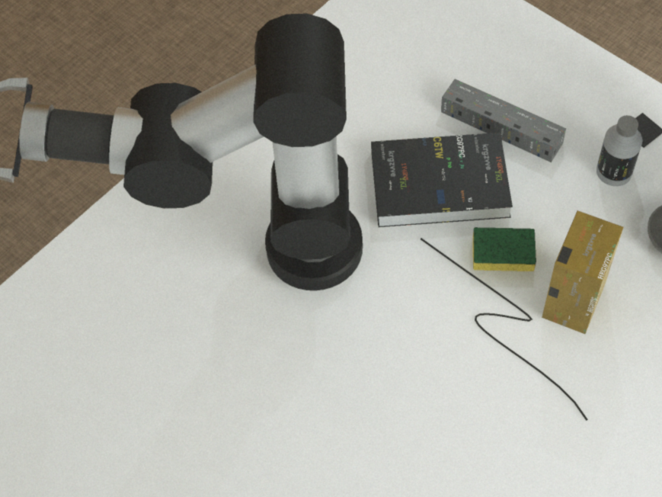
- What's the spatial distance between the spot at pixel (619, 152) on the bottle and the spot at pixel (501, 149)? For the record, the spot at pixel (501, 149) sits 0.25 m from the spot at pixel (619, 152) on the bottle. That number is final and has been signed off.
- 0.25 m
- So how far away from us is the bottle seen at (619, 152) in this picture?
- 2.37 m
